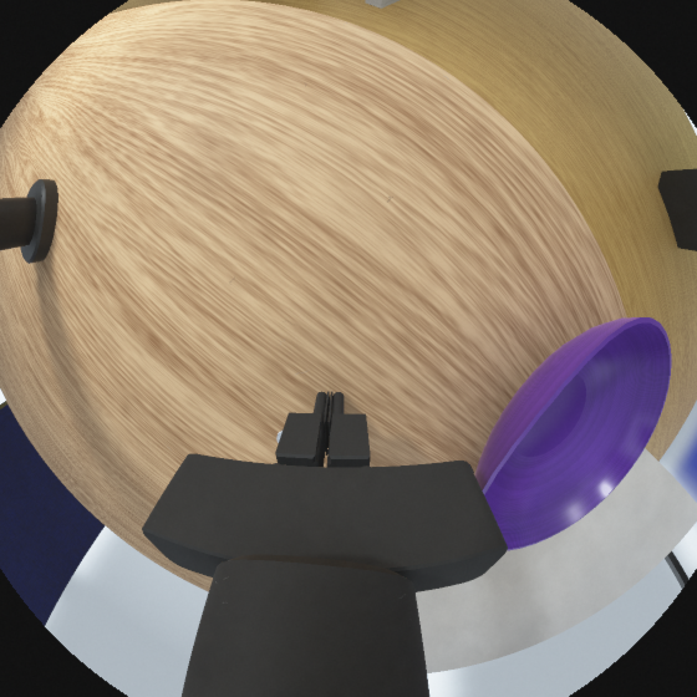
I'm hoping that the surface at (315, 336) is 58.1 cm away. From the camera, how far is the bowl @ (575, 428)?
Approximately 15.3 cm.

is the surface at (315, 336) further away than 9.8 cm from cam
Yes.

